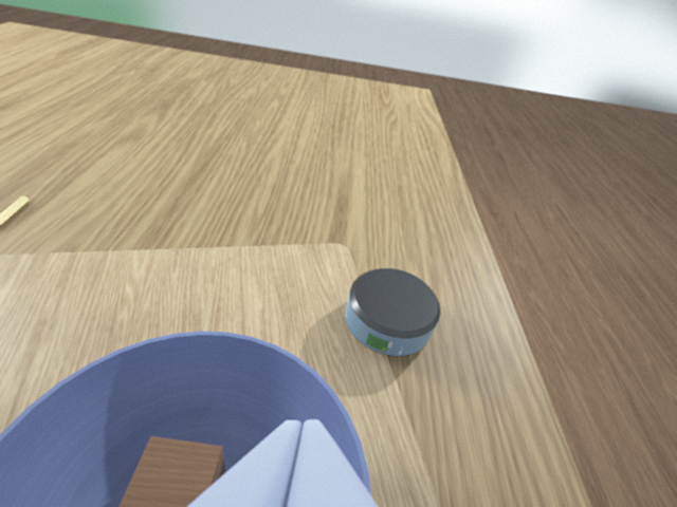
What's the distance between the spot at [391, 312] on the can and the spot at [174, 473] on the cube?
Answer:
7.8 in.
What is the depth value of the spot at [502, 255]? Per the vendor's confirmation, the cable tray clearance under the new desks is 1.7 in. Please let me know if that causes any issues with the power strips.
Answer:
73.8 in.
